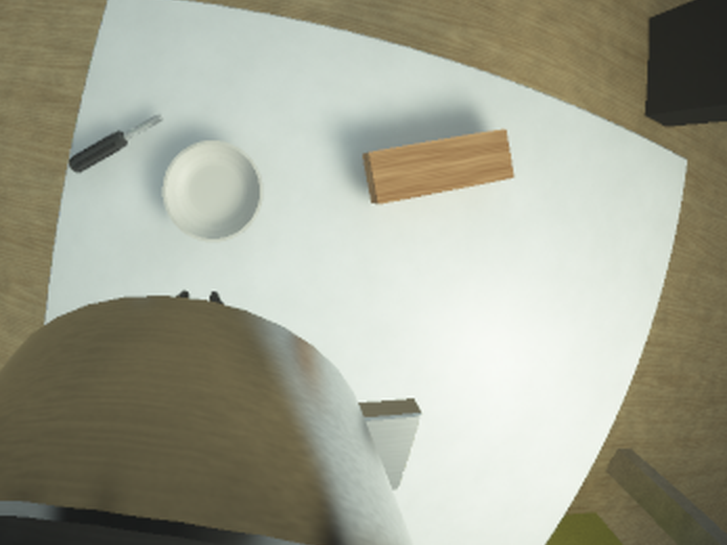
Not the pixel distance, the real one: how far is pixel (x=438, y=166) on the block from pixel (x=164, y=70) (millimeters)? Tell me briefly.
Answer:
Around 273 millimeters.
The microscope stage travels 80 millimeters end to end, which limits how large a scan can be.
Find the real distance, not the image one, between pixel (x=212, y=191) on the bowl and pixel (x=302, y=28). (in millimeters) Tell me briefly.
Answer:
Roughly 180 millimeters in a straight line.
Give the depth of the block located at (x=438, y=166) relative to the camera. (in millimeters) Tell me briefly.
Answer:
Looks like 402 millimeters.
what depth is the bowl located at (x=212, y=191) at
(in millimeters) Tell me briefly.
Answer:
It's roughly 399 millimeters from the lens.
